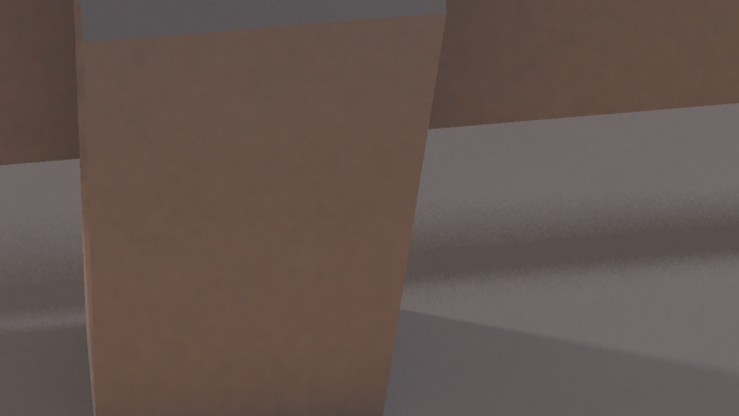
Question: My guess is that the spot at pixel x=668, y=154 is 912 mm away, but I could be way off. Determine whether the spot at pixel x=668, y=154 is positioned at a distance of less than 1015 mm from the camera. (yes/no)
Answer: no

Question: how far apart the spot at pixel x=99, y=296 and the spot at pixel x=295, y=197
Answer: They're about 63 mm apart.

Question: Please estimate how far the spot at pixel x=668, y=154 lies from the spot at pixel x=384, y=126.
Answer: It's about 227 mm.

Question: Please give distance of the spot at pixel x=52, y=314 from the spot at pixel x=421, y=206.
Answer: approx 75 mm

